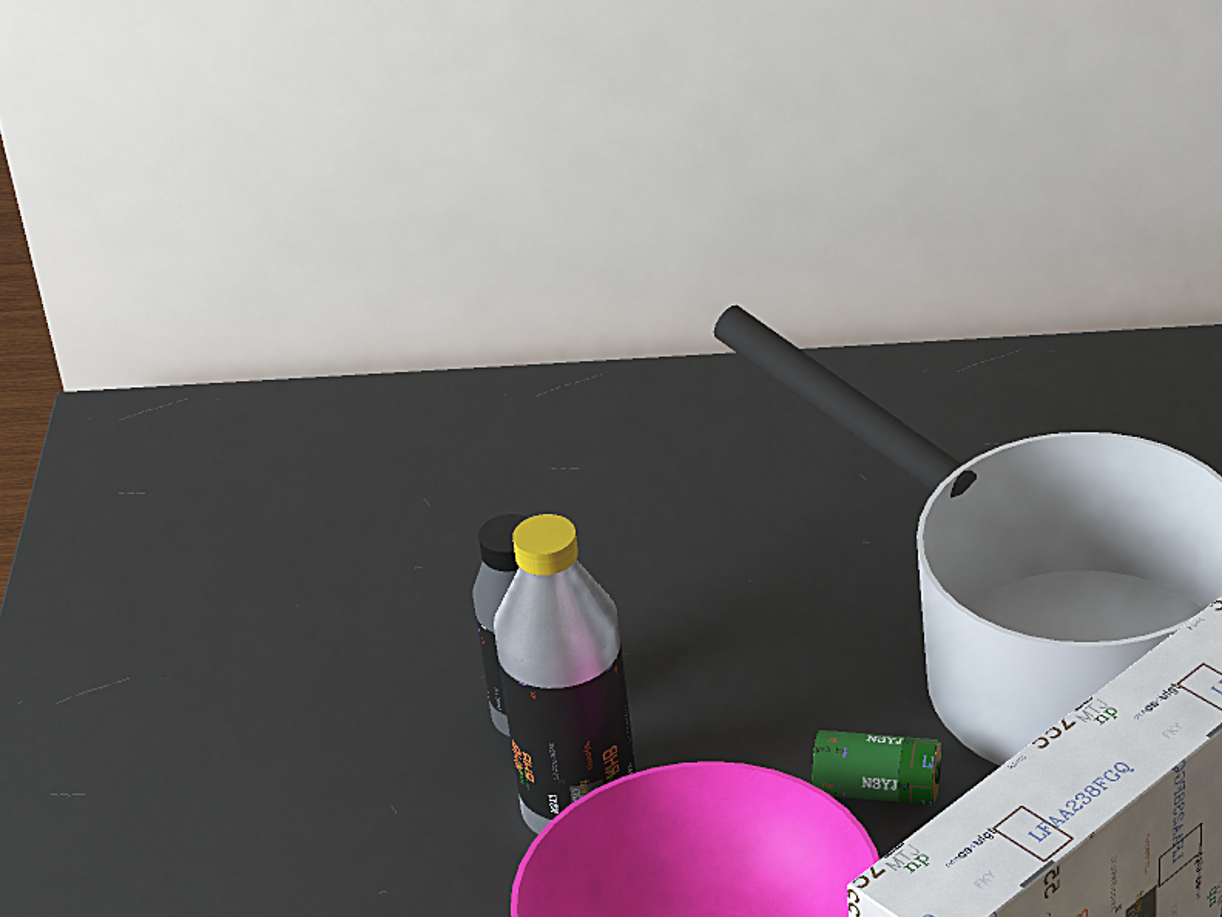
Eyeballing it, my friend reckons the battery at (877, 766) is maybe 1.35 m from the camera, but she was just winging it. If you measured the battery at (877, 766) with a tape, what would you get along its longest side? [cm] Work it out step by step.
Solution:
Distance: about 160.0 cm
Endpoints: (814, 761), (940, 772)
Size in pixels = sqrt((940 - 814)^2 + (772 - 761)^2) = 126 px
Focal length: about 3200 px
True size = distance * size in pixels / focal length = 160.0 * 126 / 3200 = 6.3 cm
